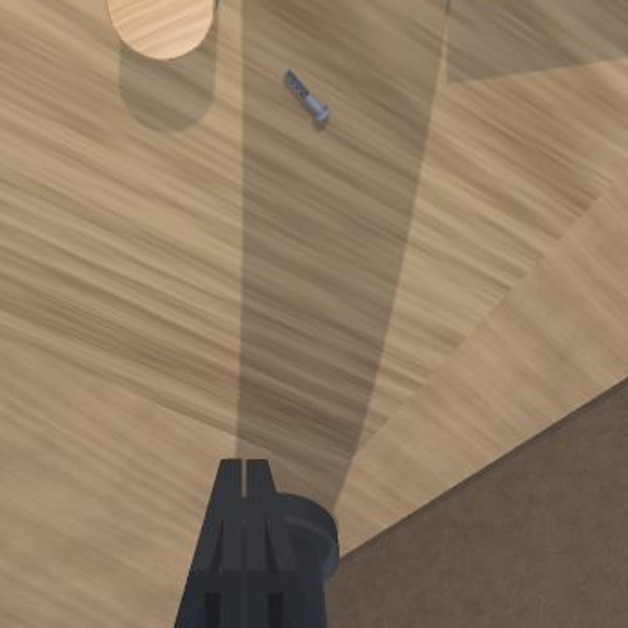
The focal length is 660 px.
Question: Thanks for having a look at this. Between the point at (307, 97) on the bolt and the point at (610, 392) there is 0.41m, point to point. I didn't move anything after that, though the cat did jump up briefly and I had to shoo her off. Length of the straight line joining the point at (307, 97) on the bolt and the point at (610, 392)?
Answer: 0.41m

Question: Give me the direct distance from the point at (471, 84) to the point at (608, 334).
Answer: 0.154m

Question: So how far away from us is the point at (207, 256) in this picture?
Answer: 0.302m

